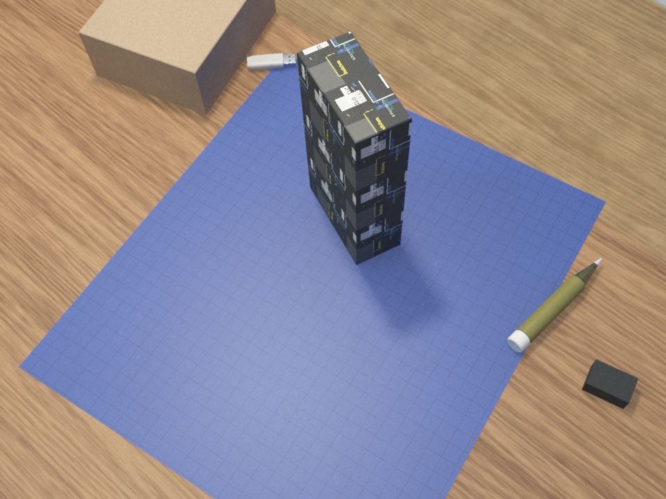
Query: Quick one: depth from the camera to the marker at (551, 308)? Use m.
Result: 0.637m
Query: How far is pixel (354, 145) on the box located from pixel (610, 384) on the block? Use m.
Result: 0.276m
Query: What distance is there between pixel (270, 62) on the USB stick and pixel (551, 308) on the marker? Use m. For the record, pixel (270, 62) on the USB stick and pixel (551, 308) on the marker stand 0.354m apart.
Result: 0.354m
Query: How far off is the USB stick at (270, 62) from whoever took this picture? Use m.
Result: 0.759m
